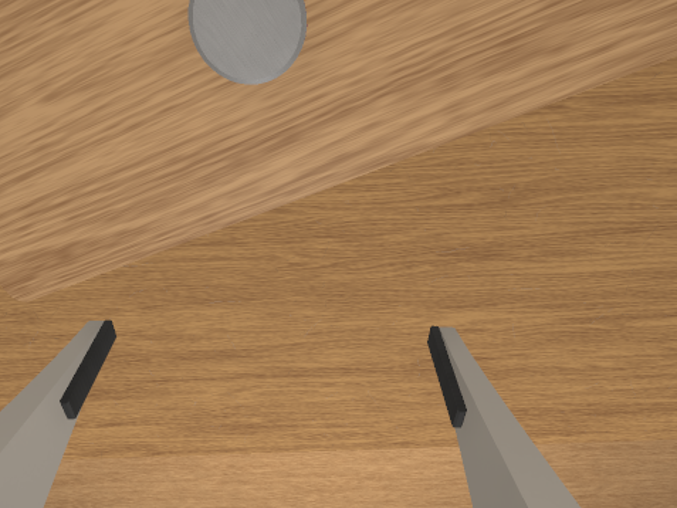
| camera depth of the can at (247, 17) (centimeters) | 31 |
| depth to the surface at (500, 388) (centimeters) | 58 |
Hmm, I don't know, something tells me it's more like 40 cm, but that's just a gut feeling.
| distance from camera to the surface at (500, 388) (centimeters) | 58 |
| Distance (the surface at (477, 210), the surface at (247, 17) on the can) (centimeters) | 27 |
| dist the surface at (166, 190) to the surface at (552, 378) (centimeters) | 50 |
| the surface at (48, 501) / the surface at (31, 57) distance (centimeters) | 207 |
